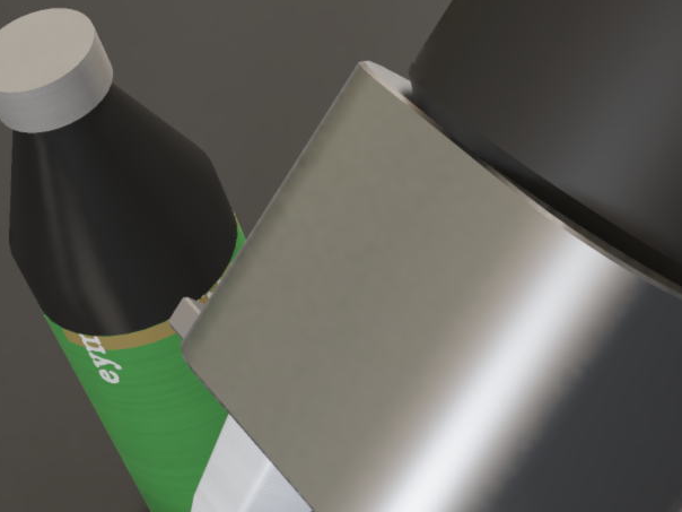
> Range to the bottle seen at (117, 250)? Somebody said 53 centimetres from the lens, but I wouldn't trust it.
53.2 centimetres
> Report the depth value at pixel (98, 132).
52.4 centimetres
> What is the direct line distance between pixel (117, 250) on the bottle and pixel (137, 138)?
2.8 centimetres
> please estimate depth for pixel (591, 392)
29.8 centimetres
